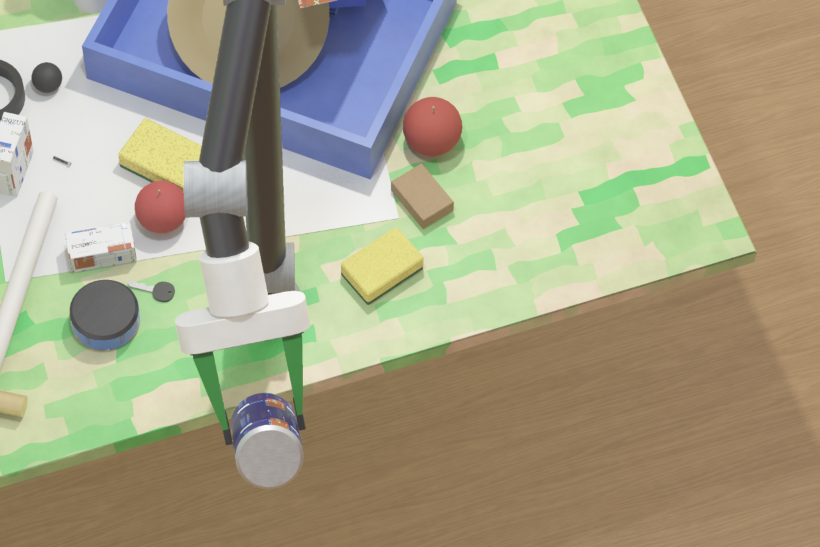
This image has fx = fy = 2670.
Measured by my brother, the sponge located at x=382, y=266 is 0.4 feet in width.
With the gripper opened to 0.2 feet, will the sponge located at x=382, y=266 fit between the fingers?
no

